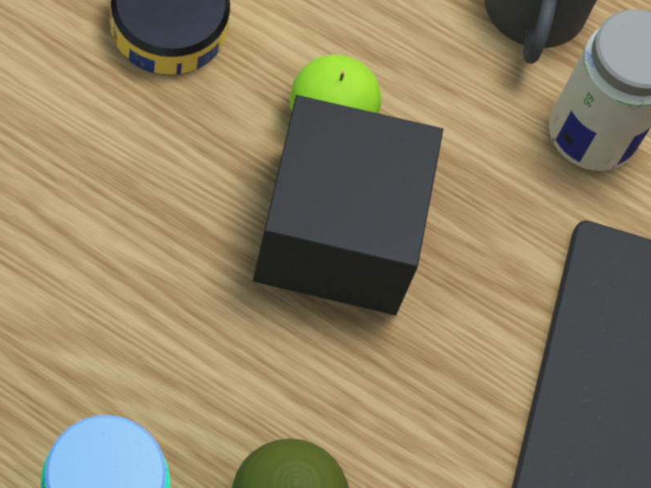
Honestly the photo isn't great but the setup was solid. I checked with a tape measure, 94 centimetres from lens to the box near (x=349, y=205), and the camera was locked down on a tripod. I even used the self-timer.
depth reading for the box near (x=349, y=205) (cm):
94
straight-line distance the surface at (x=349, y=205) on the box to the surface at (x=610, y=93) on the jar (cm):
15.8
